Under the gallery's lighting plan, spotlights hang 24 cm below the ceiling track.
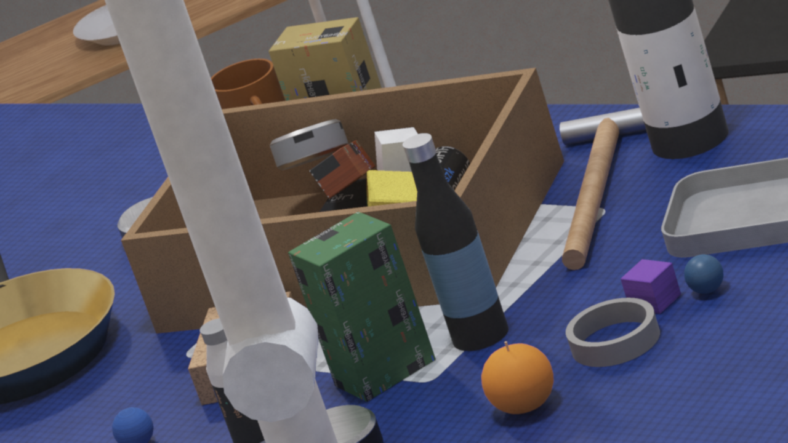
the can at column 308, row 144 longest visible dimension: 8 cm
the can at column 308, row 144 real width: 4 cm
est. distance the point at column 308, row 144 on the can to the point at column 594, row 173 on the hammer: 33 cm
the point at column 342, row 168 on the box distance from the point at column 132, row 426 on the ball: 37 cm
